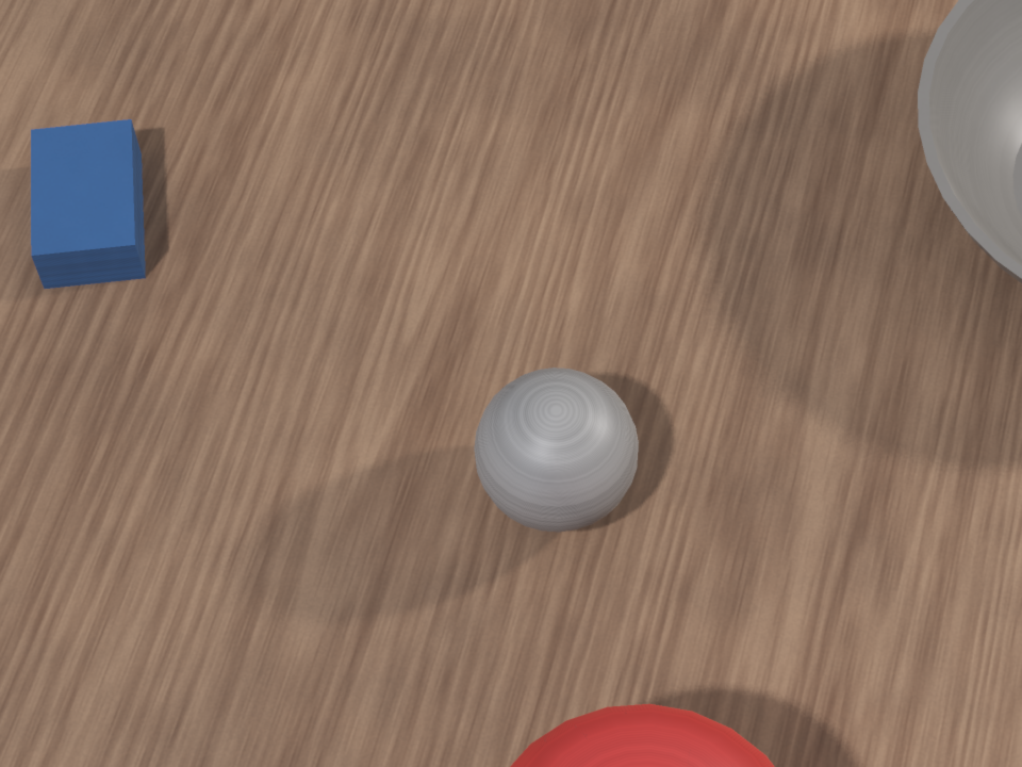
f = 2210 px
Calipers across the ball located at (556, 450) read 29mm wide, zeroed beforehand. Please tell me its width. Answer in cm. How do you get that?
Real size = 2.9 cm (your figure)
There's nothing to calculate: the width is 2.9 cm.
